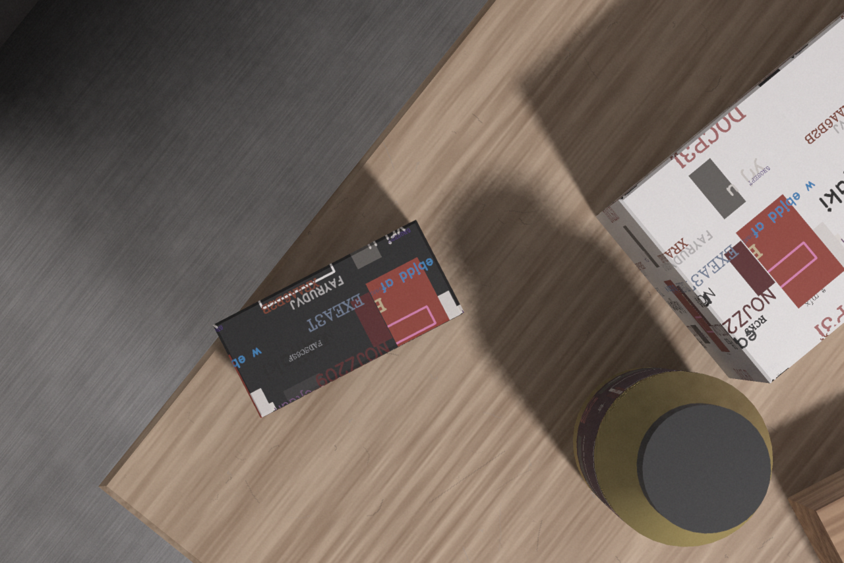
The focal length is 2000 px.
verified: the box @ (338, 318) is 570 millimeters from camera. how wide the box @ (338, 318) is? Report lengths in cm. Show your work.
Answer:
Distance from the camera = 57.0 cm (from the question)
Edges: (314, 272), (362, 365)
Size in the image = sqrt((362 - 314)^2 + (365 - 272)^2) = 105 px
Real size = distance from the camera * size in the image / focal length = 57.0 * 105 / 2000 = 3.0 cm
